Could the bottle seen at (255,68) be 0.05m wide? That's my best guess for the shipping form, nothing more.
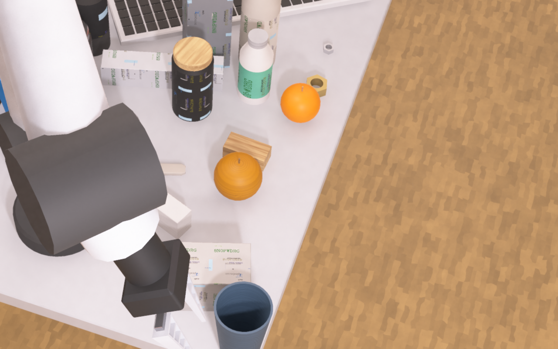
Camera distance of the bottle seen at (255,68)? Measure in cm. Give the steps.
Actual size ≈ 5.0 cm
Endpoints: (239, 65), (272, 68)
Size in pixels = √((272 − 239)² + (68 − 65)²) = 33 px
Focal length ≈ 1070 px
Depth = focal length × actual size / size in pixels = 1070 × 5.0 / 33 = 162.1 cm
